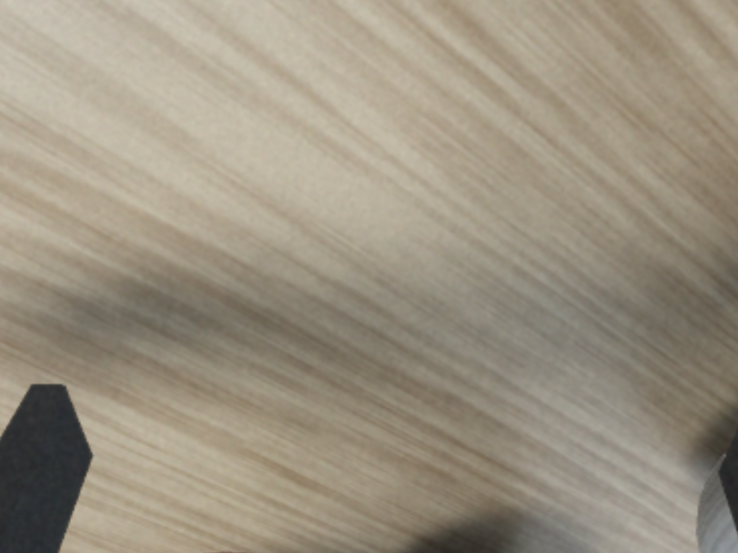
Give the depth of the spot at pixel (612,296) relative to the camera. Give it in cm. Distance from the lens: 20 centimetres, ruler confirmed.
20 centimetres
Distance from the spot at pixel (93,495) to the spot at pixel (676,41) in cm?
19 centimetres
